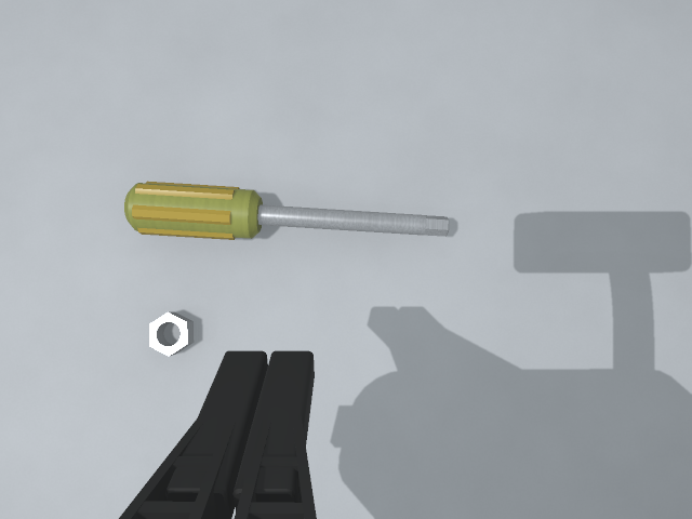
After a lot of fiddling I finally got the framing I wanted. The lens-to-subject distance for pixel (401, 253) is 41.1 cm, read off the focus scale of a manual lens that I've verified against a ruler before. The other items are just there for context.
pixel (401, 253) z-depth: 41.1 cm
